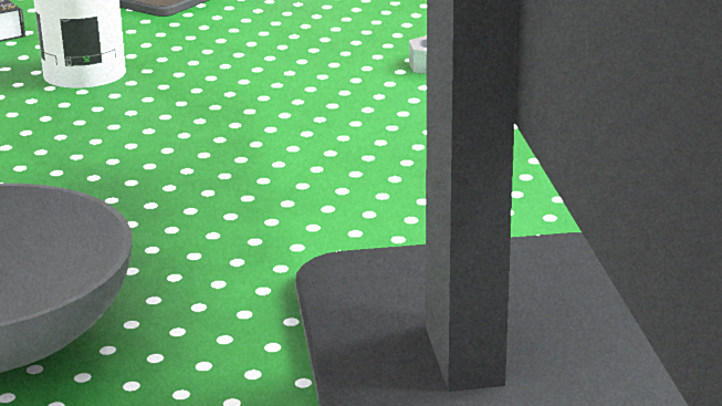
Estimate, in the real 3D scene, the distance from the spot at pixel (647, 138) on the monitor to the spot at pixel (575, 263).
about 31 centimeters
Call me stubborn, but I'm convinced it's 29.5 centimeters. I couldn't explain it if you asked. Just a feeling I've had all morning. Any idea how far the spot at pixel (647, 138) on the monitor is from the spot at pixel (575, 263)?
about 31 centimeters
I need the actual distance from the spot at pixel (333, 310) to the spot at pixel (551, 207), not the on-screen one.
about 17.4 centimeters
